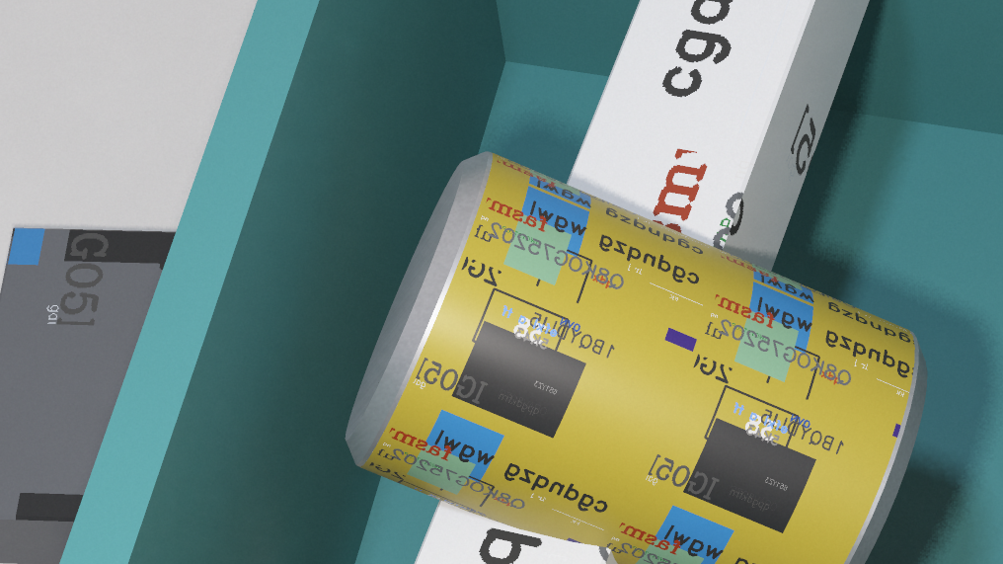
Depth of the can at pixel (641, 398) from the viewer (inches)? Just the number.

27.3

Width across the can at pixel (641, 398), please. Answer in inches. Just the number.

2.7

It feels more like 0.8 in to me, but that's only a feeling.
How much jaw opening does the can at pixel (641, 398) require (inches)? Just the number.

2.7

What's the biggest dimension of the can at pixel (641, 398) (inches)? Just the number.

4.7

